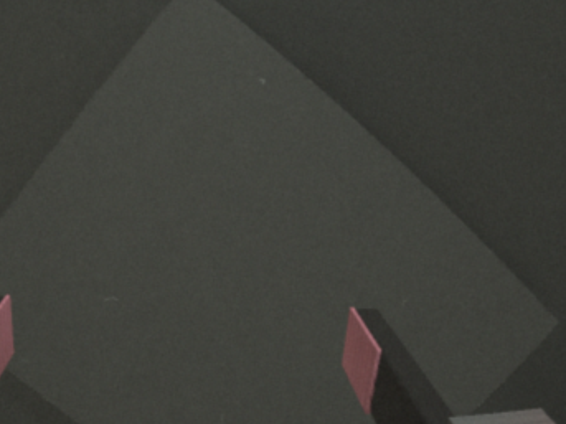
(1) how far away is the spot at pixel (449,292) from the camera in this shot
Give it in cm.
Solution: 24.9 centimetres
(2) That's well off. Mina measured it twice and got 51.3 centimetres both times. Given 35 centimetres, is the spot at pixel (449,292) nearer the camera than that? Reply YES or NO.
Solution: NO
